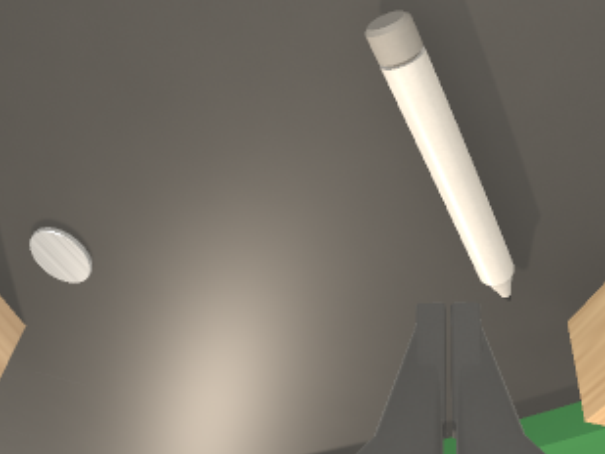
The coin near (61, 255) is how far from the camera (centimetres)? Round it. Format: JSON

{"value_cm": 18}

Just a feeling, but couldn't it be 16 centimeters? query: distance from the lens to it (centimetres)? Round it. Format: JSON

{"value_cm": 18}

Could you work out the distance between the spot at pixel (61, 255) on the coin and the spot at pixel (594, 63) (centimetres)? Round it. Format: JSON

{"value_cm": 16}

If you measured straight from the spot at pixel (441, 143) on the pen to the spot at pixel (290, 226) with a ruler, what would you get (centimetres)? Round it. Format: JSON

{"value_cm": 5}

